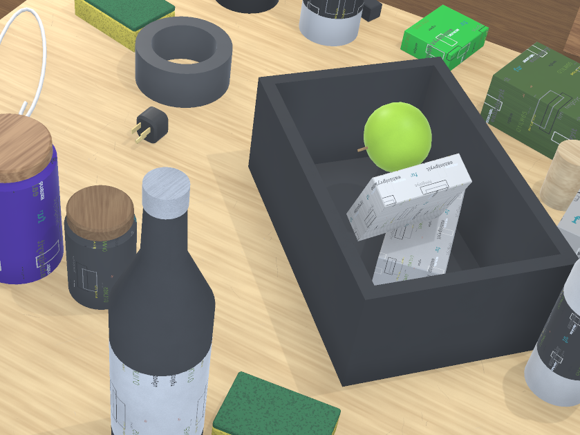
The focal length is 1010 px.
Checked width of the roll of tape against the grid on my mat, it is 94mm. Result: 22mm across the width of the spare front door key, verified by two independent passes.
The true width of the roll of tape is 94mm.
